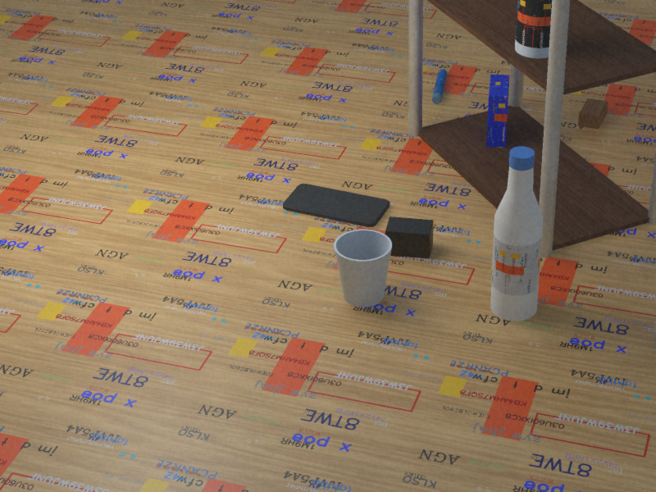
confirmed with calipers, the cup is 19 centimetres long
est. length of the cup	19 centimetres.
